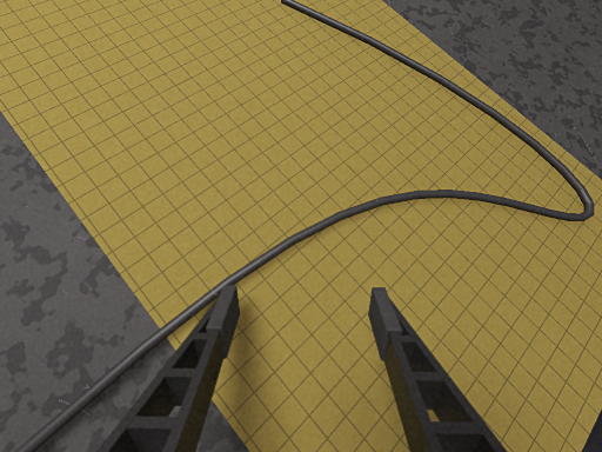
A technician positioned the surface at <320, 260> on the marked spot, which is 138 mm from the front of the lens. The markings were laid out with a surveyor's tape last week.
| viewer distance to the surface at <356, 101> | 177 mm. |
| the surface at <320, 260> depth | 138 mm. |
